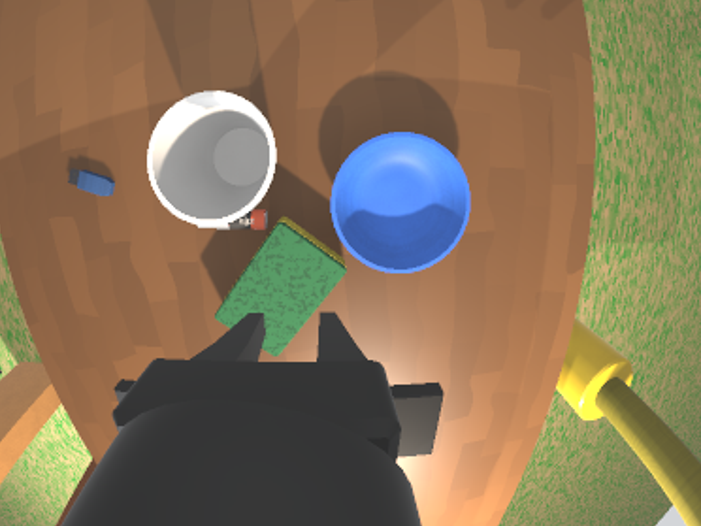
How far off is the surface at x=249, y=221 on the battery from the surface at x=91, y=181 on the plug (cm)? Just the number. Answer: 13.7
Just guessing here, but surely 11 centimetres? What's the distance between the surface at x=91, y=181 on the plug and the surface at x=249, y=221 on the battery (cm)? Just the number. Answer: 13.7
